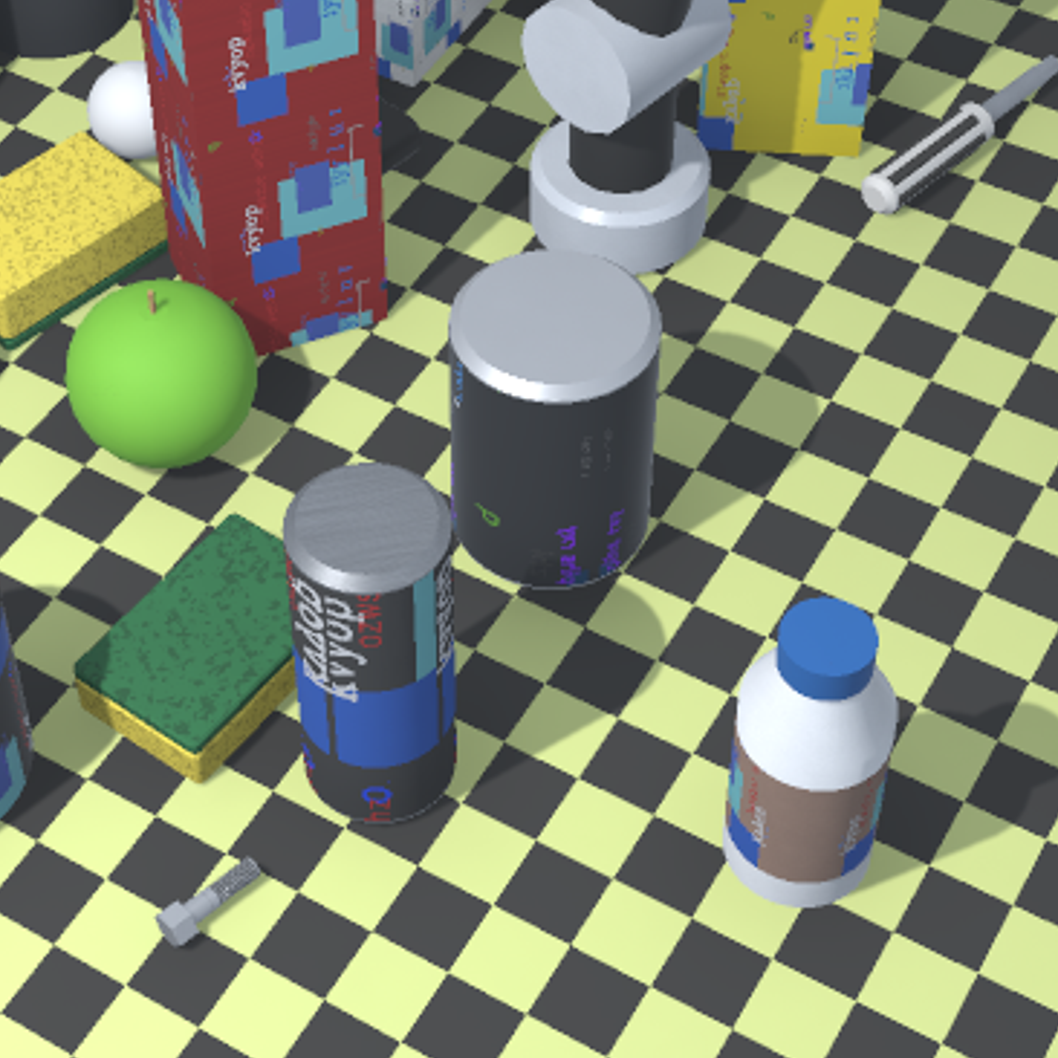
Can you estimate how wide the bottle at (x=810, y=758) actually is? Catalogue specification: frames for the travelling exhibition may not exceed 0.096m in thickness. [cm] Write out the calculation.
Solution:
Distance ~ 79.0 cm
Opposite edges: (737, 739), (884, 765)
Size in the image = sqrt((884 - 737)**2 + (765 - 739)**2) = 149 px
Focal length ~ 2530 px
Real size = distance * size in the image / focal length = 79.0 * 149 / 2530 = 4.7 cm
